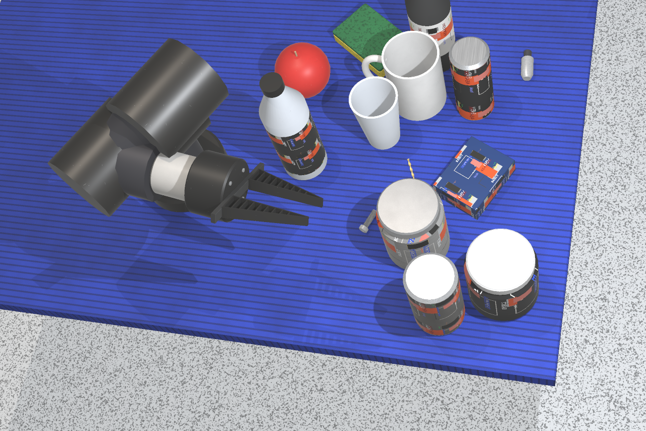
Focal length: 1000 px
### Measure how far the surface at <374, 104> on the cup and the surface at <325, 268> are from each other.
242 mm.

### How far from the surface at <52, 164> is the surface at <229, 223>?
317 mm.

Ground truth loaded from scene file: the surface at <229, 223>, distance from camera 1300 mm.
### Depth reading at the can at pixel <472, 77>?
1203 mm.

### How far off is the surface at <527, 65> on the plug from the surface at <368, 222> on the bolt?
293 mm.

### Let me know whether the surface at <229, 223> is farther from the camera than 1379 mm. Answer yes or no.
No.

